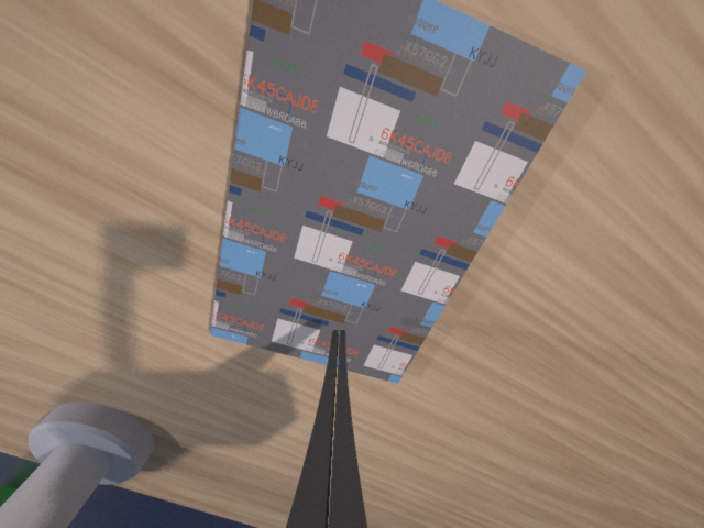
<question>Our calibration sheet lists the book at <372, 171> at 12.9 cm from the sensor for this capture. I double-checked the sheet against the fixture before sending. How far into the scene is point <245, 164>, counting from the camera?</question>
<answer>12.9 cm.</answer>
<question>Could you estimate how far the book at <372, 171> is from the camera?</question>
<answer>12.9 cm.</answer>
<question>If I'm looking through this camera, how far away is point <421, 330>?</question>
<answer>17.2 cm.</answer>
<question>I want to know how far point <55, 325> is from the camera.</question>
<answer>18.9 cm.</answer>
